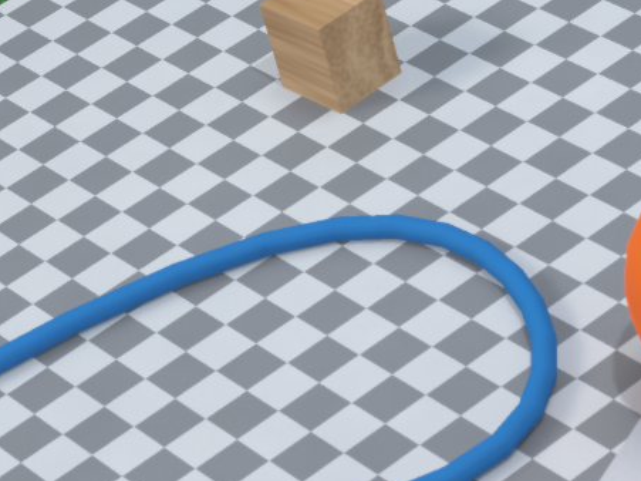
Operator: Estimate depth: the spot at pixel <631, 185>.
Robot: About 0.816 m
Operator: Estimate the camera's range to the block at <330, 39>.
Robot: About 0.861 m
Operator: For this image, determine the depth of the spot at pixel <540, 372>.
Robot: About 0.755 m
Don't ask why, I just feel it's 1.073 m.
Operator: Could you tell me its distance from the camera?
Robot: About 0.755 m
